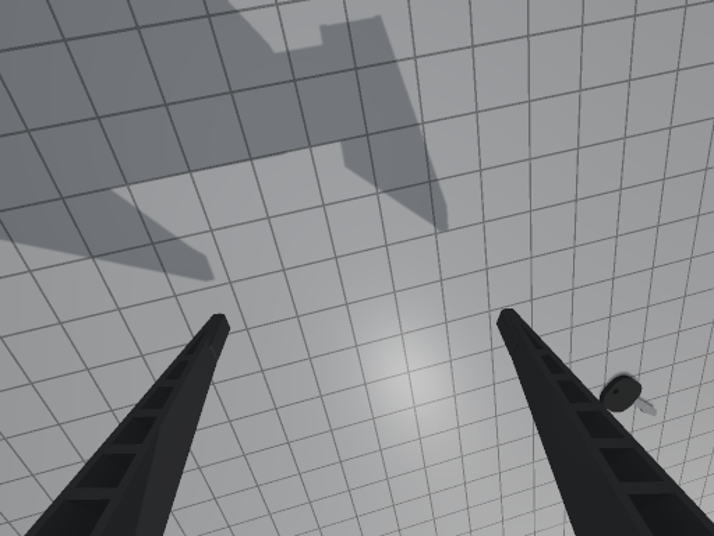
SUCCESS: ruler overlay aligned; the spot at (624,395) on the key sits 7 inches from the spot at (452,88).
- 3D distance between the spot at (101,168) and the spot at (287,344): 3 inches
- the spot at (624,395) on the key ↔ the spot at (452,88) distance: 7 inches
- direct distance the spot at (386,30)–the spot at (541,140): 3 inches
